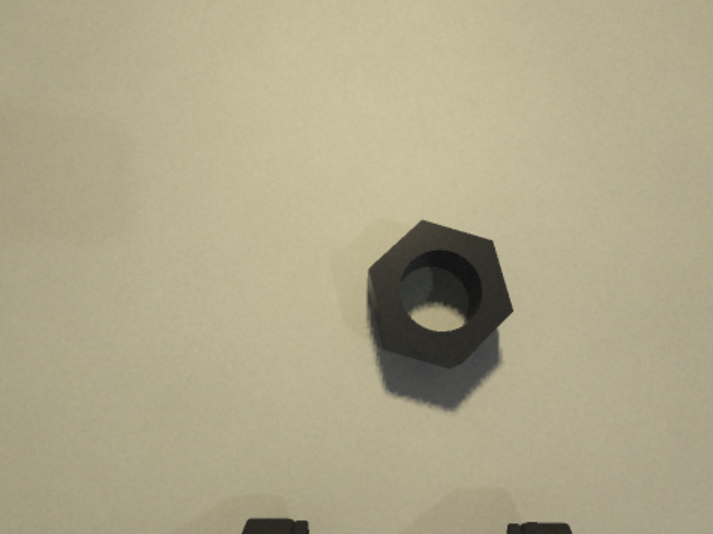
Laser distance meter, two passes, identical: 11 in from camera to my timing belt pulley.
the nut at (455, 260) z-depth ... 4.6 in
